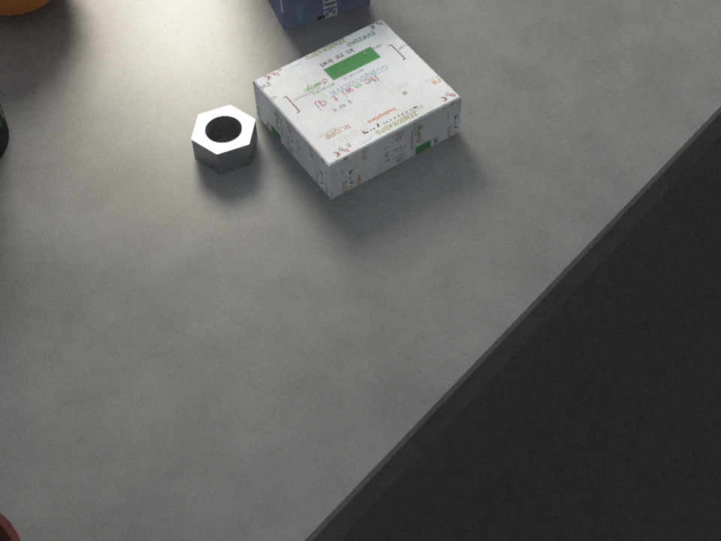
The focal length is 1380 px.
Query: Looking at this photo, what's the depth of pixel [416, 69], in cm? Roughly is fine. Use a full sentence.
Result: Seen from the camera, pixel [416, 69] lies at a depth of 77 cm.
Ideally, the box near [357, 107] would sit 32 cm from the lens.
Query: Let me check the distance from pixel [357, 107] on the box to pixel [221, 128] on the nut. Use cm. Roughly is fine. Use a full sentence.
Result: Measured in 3D, the distance from pixel [357, 107] on the box to pixel [221, 128] on the nut is 8 cm.
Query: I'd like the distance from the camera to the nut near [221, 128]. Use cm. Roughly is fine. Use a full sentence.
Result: Measured from the camera, the nut near [221, 128] is 77 cm away.
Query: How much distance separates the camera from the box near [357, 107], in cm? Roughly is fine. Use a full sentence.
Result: The depth of the box near [357, 107] is 75 cm.
